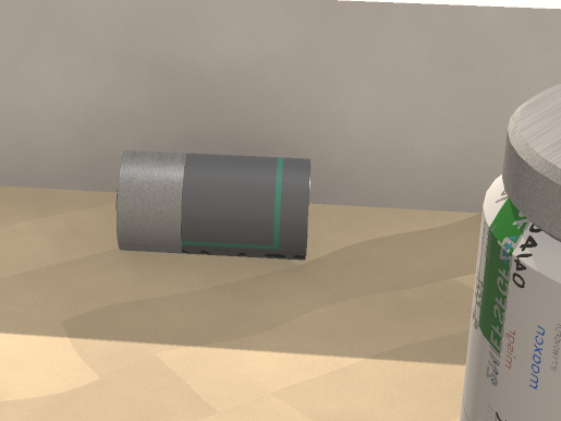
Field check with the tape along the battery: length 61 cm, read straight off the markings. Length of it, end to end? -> It looks closer to 61 mm, so I'd double-check that 61 cm.
